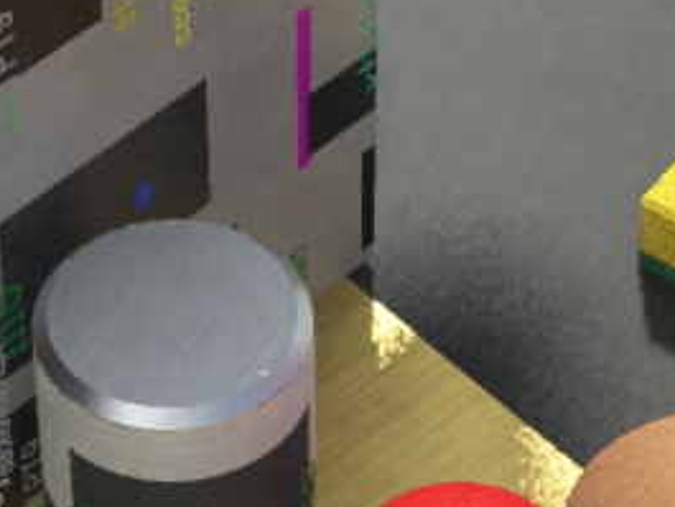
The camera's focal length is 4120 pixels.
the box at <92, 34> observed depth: 106.6 centimeters
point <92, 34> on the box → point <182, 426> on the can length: 10.4 centimeters
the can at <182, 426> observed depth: 105.7 centimeters
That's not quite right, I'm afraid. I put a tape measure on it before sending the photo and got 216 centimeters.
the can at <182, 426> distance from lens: 216 centimeters
